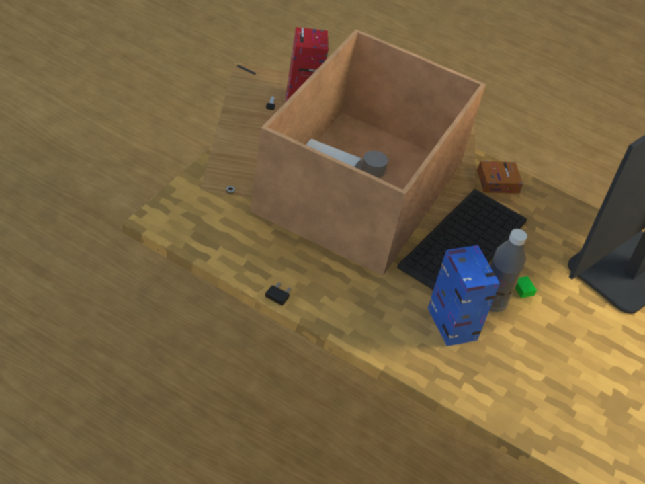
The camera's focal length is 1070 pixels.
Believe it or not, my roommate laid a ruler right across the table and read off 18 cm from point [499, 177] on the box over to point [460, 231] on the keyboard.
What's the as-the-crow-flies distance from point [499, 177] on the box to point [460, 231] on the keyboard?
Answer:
18 cm.
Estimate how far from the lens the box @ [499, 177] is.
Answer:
218 cm.
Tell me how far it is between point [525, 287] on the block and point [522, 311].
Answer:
5 cm.
